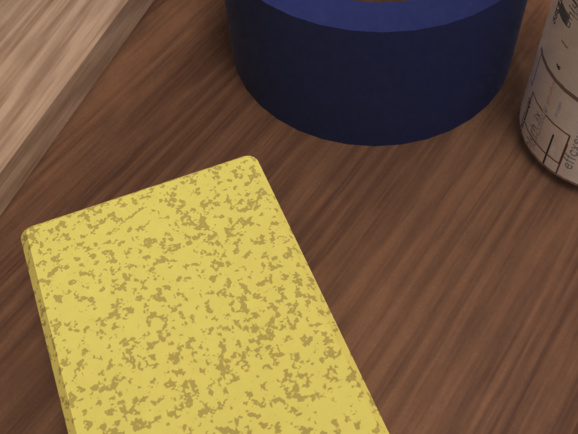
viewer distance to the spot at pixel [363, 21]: 8.4 inches
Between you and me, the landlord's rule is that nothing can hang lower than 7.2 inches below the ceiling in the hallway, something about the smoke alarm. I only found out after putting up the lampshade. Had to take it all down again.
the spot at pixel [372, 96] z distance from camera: 9.1 inches
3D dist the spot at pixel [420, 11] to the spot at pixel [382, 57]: 0.6 inches
